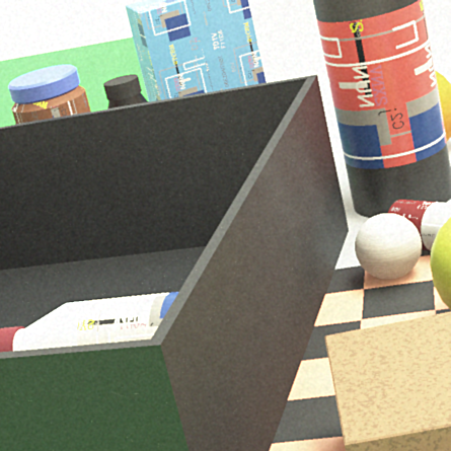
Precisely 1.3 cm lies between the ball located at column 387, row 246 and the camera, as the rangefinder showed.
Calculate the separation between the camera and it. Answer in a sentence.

I think there's been a mix-up: it looks like 77.3 cm, not 1.3 cm.

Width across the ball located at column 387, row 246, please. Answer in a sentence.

My estimate is 4.1 cm.

